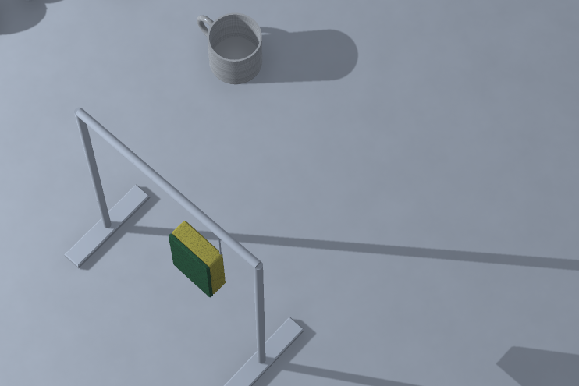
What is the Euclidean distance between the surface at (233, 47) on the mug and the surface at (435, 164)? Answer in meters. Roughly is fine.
0.4
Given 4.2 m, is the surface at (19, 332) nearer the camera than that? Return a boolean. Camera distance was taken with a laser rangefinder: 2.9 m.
True
